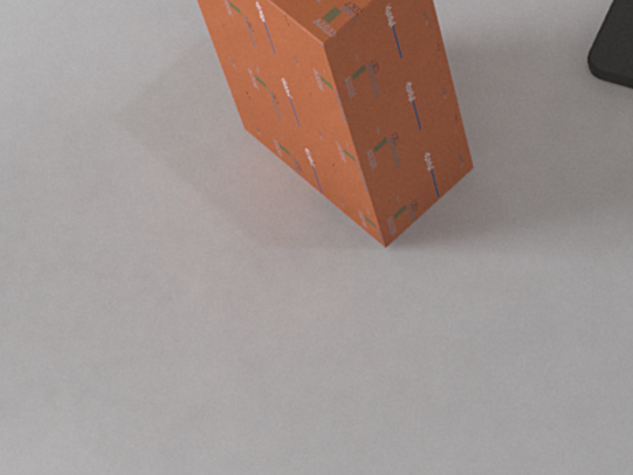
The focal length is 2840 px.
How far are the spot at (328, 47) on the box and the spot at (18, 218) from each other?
0.26 m
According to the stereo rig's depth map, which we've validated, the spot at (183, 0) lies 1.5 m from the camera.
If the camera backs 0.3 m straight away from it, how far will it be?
1.8 m
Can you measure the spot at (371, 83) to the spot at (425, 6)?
0.04 m
